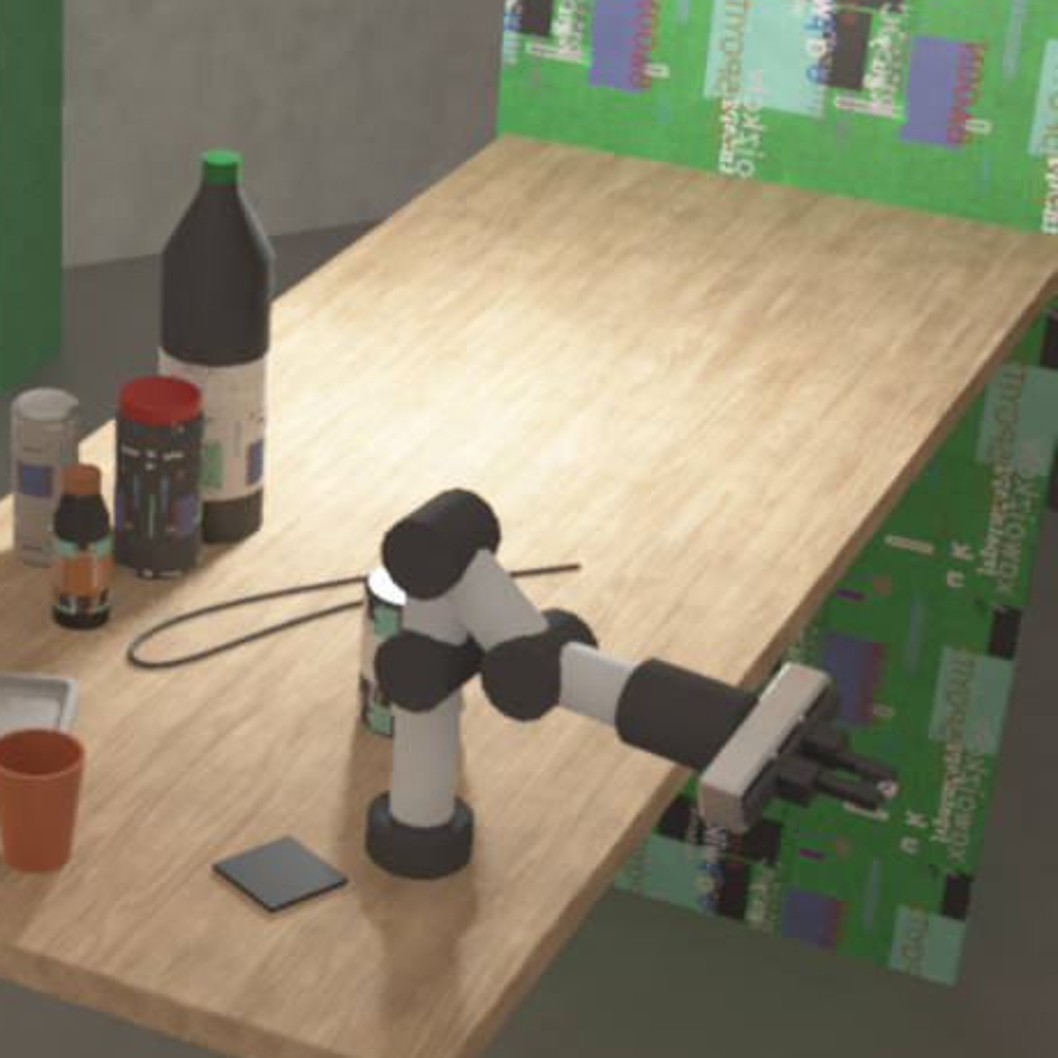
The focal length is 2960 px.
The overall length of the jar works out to 0.5 feet.
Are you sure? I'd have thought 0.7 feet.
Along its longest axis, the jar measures 0.5 feet.
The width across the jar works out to 0.2 feet.
